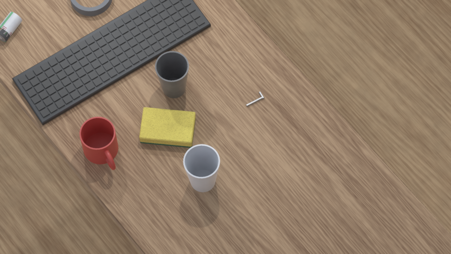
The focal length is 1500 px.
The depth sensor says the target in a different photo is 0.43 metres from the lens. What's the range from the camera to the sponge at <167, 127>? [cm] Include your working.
Real size ≈ 7.9 cm
Endpoints: (165, 145), (169, 109)
Apparent size = √((169 − 165)² + (145 − 109)²) = 36 px
Depth = focal length × real size / apparent size = 1500 × 7.9 / 36 = 329.2 cm
